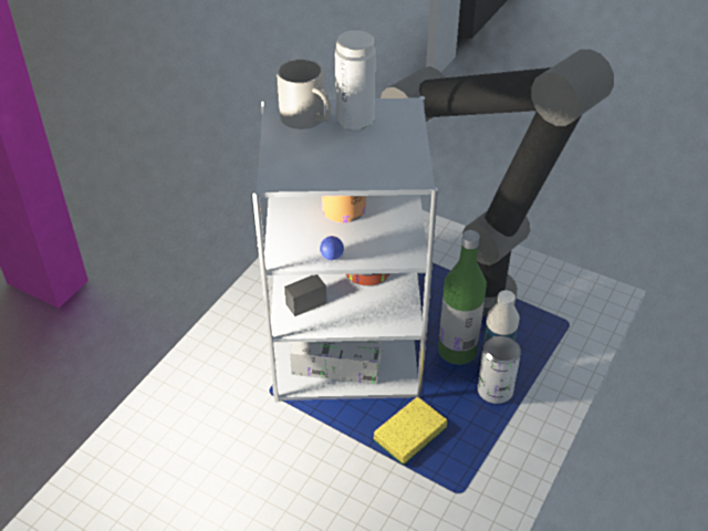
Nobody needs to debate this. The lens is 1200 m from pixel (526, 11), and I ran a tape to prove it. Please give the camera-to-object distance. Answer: I think there's been a mix-up: it looks like 4.52 m, not 1200 m.
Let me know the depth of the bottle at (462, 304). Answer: About 1.65 m.
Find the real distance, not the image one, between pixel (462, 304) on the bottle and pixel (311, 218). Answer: Around 0.32 m, point to point.
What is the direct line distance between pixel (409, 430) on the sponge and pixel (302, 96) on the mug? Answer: I get 0.62 m.
